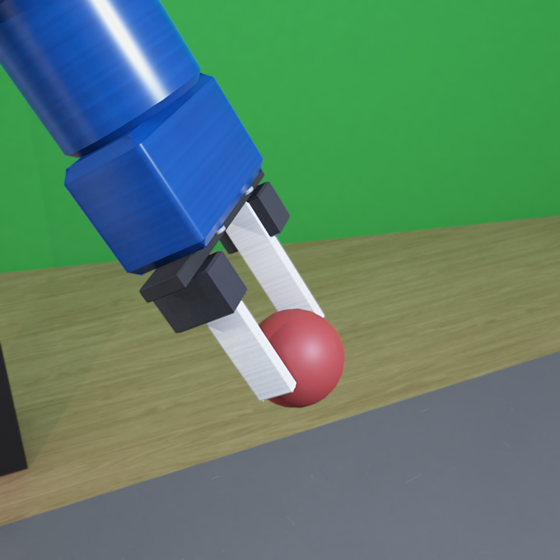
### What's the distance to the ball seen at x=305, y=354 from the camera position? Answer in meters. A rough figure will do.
0.32 meters or so.

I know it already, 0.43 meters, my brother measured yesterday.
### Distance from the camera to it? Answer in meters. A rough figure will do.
That's 0.43 meters.

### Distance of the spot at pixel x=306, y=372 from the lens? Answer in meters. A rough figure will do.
It's 0.43 meters away.

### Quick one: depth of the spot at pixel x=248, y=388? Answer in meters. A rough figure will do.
The depth is 2.99 meters.

